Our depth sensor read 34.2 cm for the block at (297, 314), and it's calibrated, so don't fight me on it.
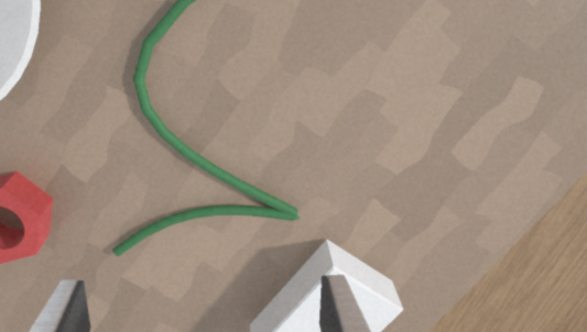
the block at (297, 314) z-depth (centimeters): 34.2
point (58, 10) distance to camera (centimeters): 29.3
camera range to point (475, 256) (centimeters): 37.3
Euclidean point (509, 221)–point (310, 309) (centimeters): 13.4
